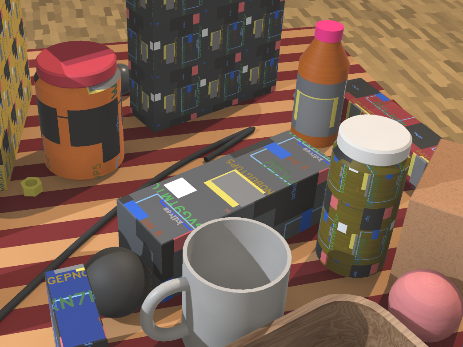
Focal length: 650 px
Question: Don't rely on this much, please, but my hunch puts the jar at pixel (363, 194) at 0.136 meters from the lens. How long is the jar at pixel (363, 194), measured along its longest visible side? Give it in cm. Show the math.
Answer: Depth: about 55.8 cm
Edges: (341, 275), (381, 116)
Apparent span = sqrt((381 - 341)^2 + (275 - 116)^2) = 164 px
Actual span = depth * apparent span / focal length = 55.8 * 164 / 650 = 14.1 cm
